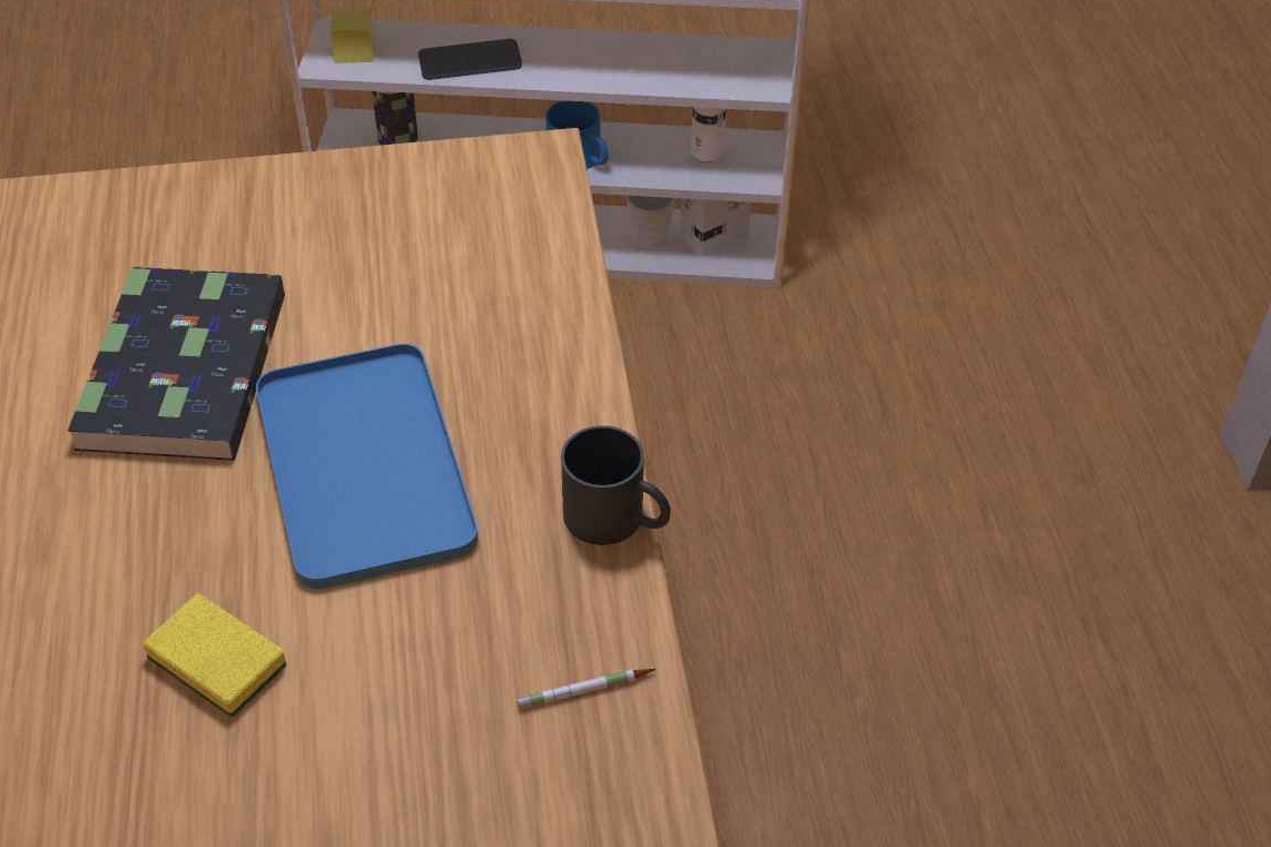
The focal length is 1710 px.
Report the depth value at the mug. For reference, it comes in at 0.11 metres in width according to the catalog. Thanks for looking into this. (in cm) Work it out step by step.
True size ≈ 11.0 cm (given)
Opposite edges: (562, 499), (643, 471)
Size in the image = √((643 - 562)² + (499 - 471)²) = 86 px
Distance = focal length · true size / size in the image = 1710 · 11.0 / 86 = 218.7 cm
